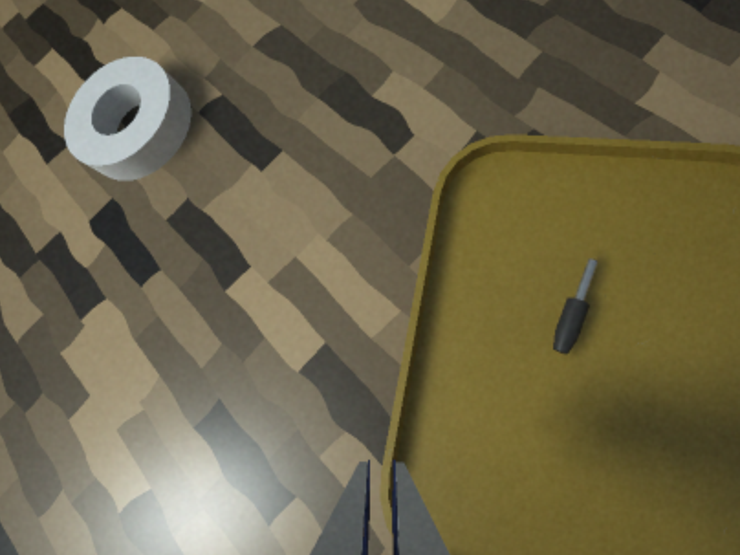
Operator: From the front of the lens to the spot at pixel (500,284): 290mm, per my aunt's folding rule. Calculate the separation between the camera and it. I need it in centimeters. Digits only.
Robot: 29
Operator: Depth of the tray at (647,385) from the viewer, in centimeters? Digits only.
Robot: 25.7
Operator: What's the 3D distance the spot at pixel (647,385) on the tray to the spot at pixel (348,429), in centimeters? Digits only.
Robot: 16.2
